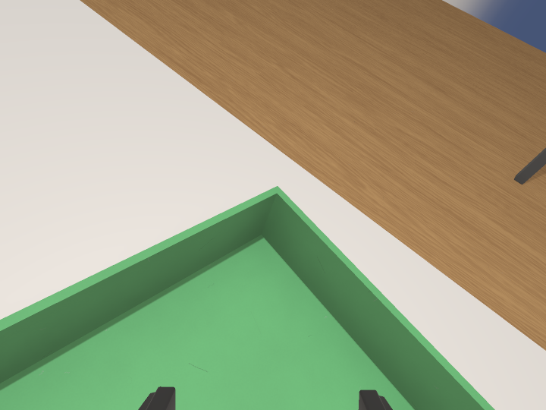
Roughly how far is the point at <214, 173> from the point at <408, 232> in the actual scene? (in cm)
126.7 cm
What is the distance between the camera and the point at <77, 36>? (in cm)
38.7 cm
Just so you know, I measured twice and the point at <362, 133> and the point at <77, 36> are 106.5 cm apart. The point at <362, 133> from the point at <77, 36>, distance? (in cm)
106.5 cm
